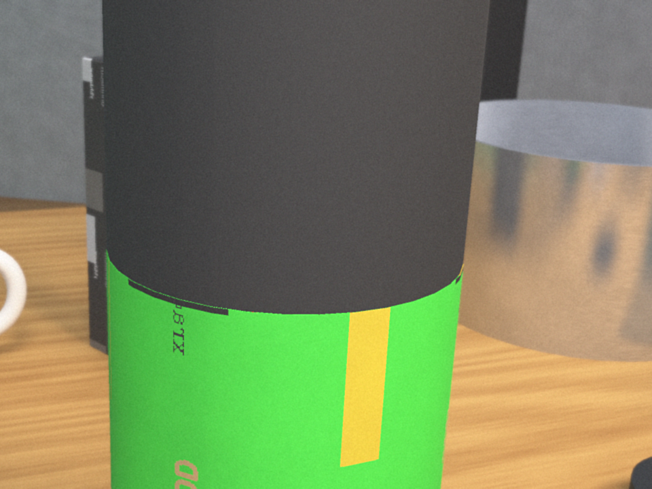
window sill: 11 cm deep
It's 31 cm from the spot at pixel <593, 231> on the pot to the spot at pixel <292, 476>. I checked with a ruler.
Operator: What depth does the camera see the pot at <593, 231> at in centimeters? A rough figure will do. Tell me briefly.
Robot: 46 cm from the camera.
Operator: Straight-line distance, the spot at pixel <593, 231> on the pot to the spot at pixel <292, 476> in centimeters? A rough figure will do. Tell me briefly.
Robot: I'll go with the given 31 cm.
